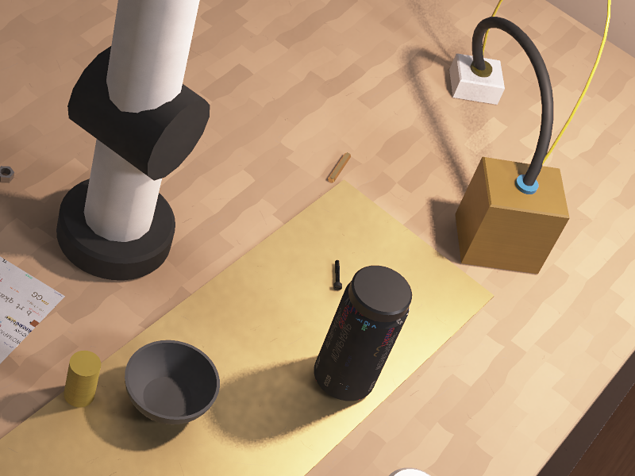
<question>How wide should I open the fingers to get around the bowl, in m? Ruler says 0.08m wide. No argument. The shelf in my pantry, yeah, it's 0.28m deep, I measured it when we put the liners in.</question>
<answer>0.08m</answer>
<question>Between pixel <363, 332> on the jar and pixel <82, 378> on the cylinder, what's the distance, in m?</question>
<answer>approx. 0.24m</answer>
